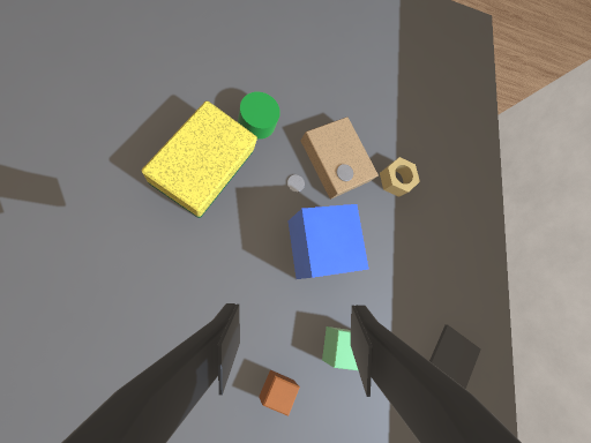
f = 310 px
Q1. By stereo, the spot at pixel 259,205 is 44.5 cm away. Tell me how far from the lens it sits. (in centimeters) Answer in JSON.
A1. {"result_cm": 44.5}

